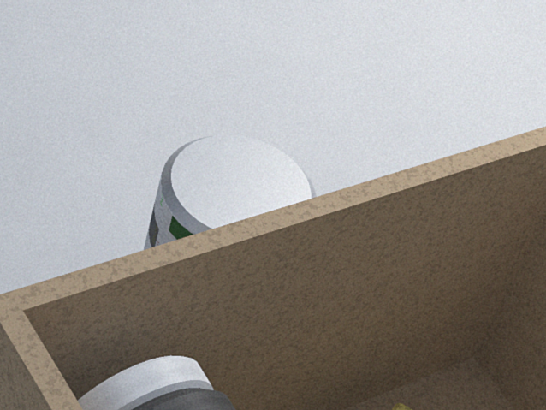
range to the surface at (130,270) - 22in
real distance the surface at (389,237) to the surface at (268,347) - 2.9in
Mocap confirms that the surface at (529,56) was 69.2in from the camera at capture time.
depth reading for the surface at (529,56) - 69.2in
